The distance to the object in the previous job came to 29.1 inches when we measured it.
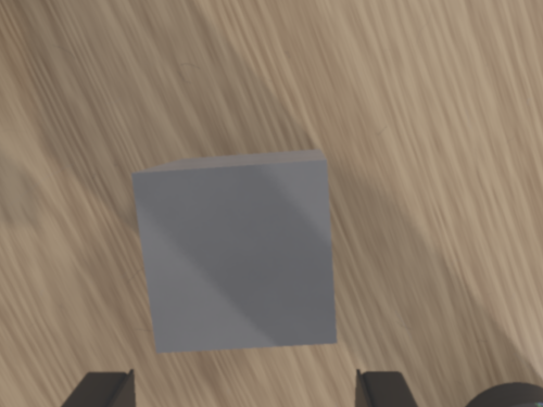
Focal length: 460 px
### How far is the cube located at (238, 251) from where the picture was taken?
5.1 inches

